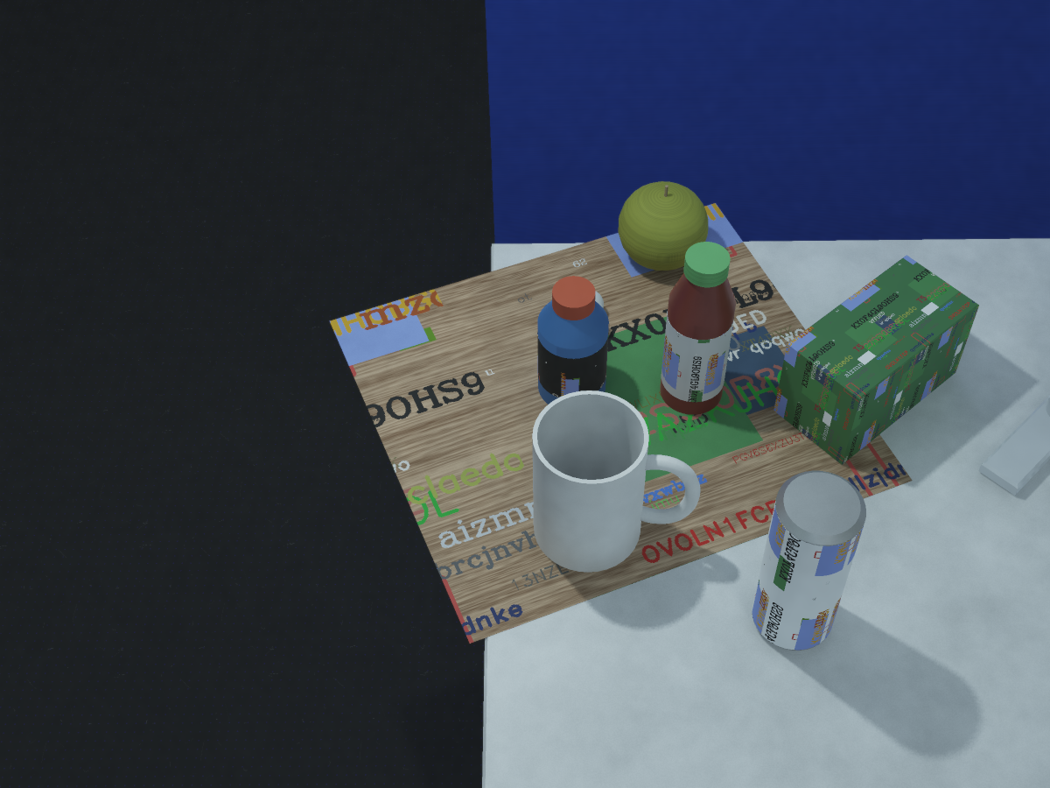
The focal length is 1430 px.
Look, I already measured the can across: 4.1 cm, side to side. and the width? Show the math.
Actual size ≈ 4.1 cm (as stated)
Answer: 4.1 cm
